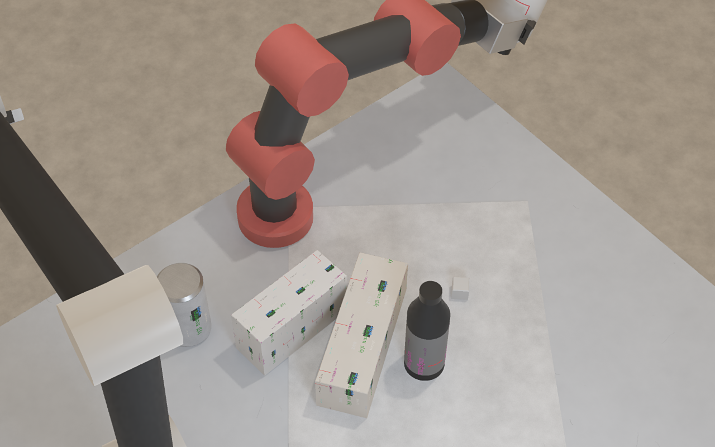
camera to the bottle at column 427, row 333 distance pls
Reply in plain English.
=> About 155 cm.
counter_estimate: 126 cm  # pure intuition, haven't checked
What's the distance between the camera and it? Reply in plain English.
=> Close to 155 cm.
